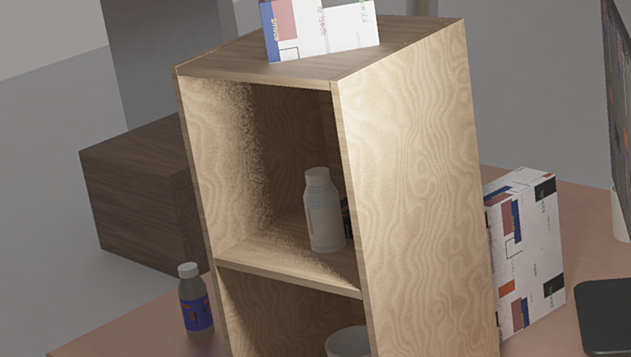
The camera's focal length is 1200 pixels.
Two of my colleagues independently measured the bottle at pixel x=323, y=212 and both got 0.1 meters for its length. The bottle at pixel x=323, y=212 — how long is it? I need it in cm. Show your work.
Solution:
Physical size ~ 10.0 cm (given)
There's nothing to calculate: the length is 10.0 cm.
